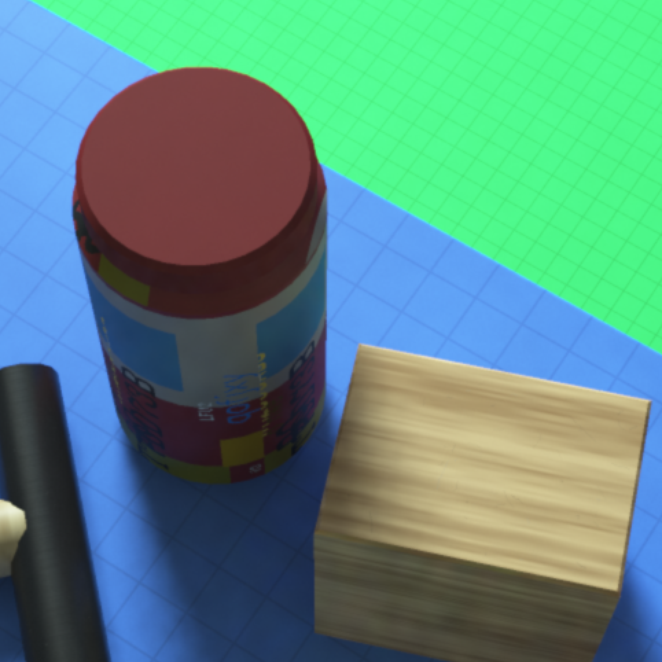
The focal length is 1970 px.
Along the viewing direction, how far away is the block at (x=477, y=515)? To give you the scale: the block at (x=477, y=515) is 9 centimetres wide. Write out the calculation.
Physical size = 9.0 cm (as stated)
Endpoints: (326, 487), (626, 547)
Size in pixels = √((626 − 326)² + (547 − 487)²) = 306 px
Distance from the camera = focal length × physical size ÷ size in pixels = 1970 × 9.0 ÷ 306 = 57.9 cm
